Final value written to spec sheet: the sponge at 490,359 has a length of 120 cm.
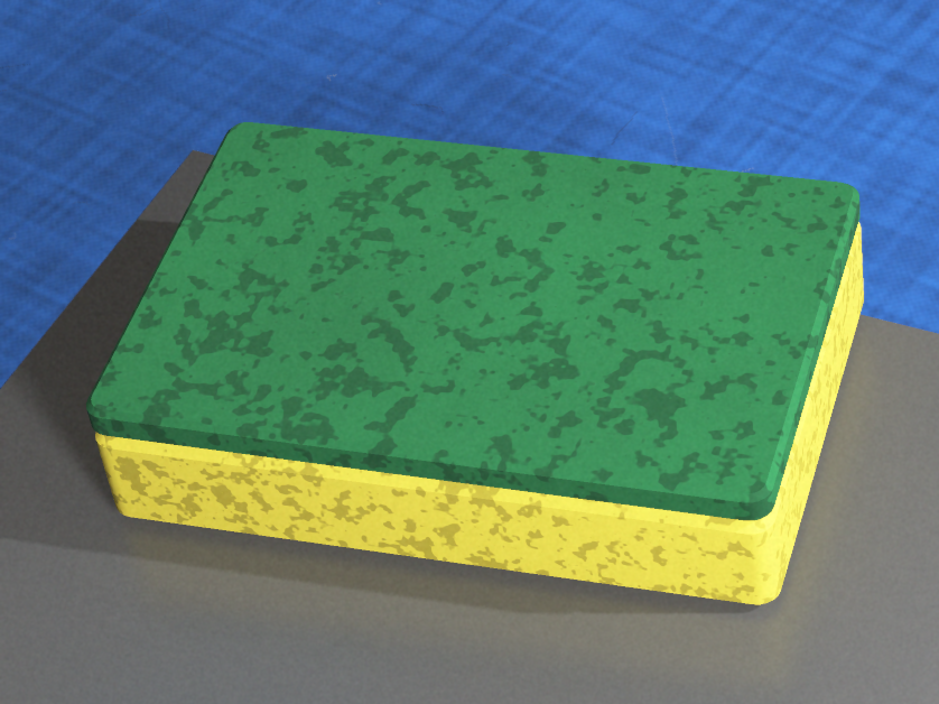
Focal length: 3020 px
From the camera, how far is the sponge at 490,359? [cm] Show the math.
120 cm can't be right, so I'll go by the picture.
Real size: about 11.5 cm
Edge pixels: (139, 301), (835, 398)
Size in the image = sqrt((835 - 139)^2 + (398 - 301)^2) = 703 px
Depth = focal length * real size / size in the image = 3020 * 11.5 / 703 = 49.4 cm
